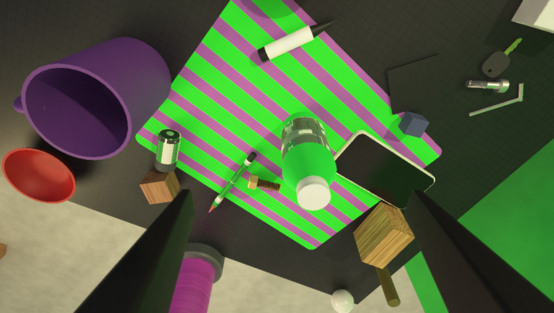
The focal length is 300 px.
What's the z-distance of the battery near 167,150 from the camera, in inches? approx. 14.3 in
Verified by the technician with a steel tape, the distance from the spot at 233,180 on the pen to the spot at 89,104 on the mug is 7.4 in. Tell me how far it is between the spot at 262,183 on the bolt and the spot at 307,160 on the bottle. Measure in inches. approx. 5.4 in
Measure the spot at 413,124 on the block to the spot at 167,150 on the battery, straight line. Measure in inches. approx. 11.6 in
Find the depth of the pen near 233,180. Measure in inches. approx. 16 in
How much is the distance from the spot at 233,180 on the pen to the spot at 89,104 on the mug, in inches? 7.4 in
